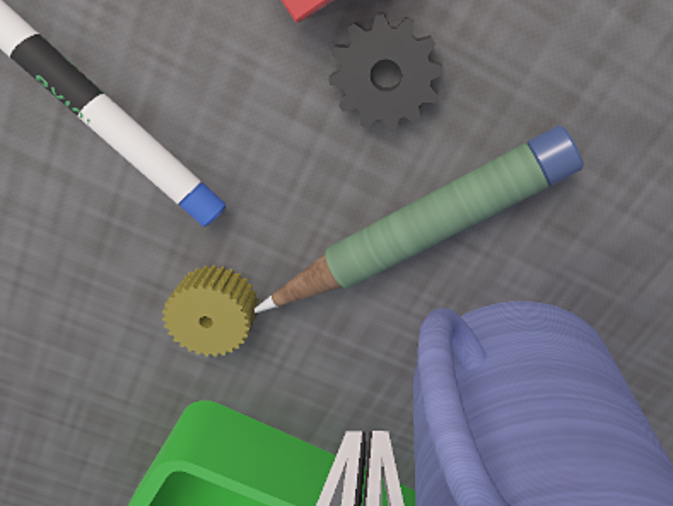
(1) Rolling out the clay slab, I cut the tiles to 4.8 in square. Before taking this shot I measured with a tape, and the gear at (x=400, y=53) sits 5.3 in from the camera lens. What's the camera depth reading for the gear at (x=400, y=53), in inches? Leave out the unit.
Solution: 5.3
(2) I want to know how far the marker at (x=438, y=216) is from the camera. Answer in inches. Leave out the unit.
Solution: 5.8
